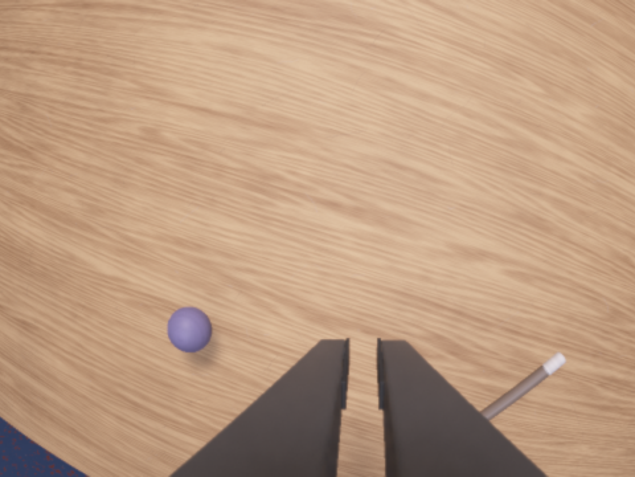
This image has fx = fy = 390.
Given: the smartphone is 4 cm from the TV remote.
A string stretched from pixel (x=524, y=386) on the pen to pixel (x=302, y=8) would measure 25 cm.
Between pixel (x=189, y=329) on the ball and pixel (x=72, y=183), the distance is 12 cm.
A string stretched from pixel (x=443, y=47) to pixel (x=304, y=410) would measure 19 cm.
